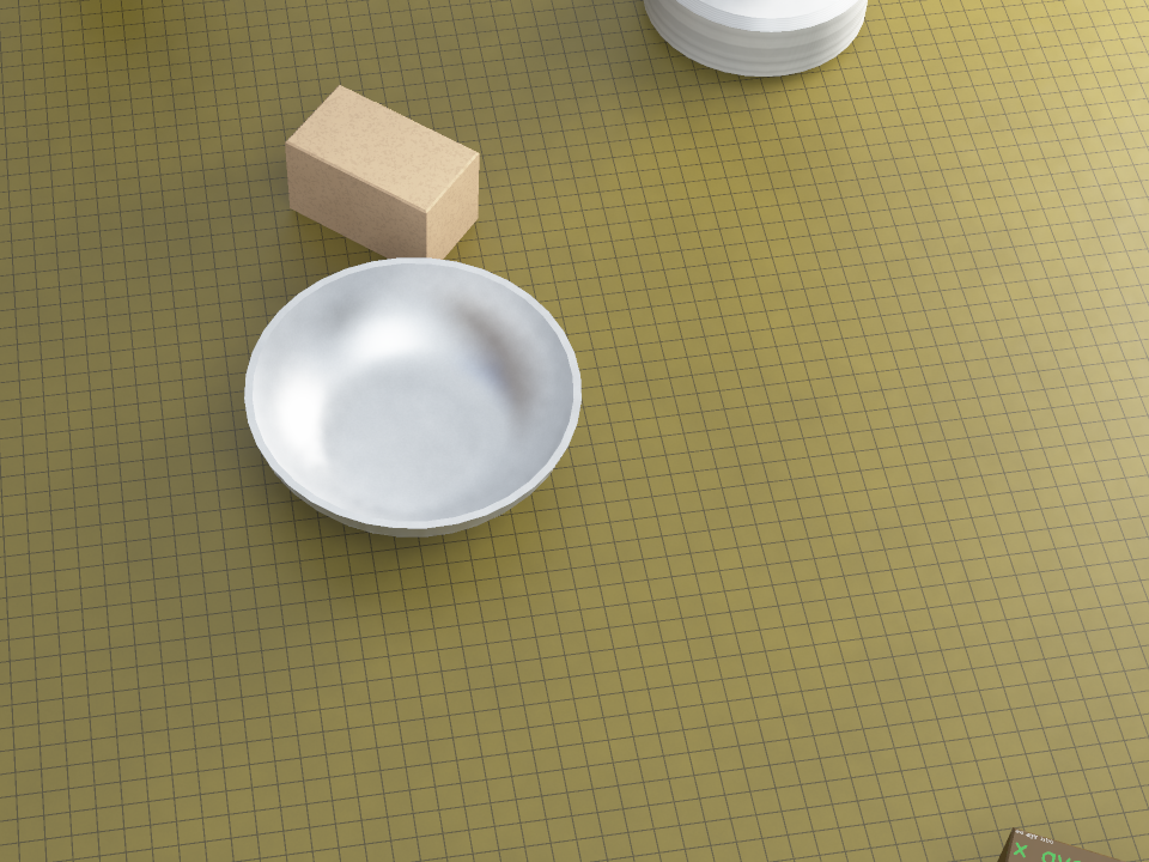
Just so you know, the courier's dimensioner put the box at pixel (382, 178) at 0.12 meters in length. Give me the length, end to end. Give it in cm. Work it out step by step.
Real size ≈ 12.0 cm (as stated)
So the length is 12.0 cm.
